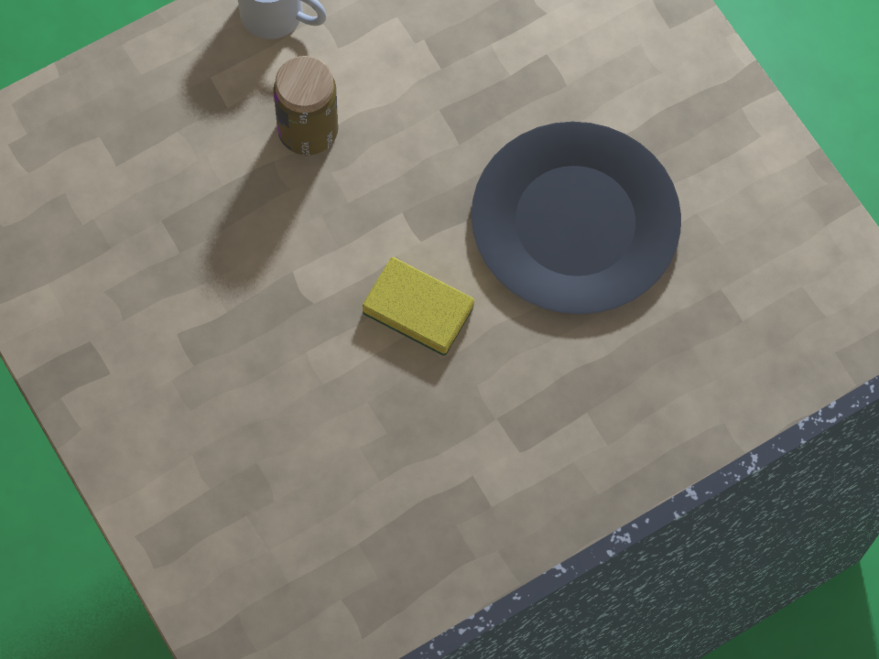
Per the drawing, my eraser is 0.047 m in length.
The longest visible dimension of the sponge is 0.11 m.
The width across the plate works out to 0.23 m.
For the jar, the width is 0.07 m.
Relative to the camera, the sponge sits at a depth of 2.47 m.
